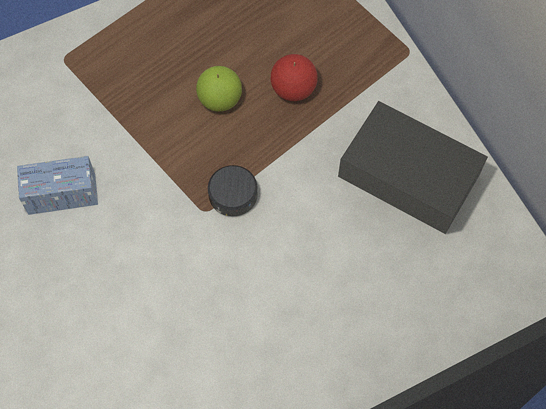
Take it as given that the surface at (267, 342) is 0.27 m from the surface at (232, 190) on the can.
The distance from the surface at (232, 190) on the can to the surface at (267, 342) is 0.27 m.
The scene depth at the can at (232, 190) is 1.66 m.
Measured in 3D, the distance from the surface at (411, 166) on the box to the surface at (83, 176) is 0.56 m.
